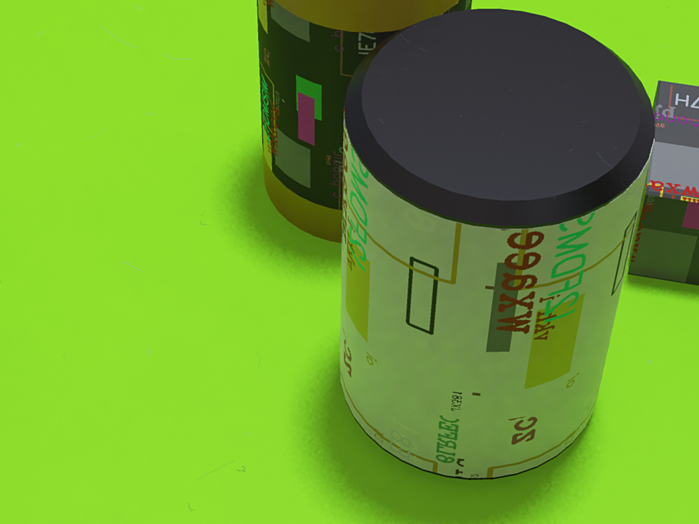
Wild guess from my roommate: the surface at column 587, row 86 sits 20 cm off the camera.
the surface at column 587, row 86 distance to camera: 38 cm
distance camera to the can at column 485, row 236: 36 cm
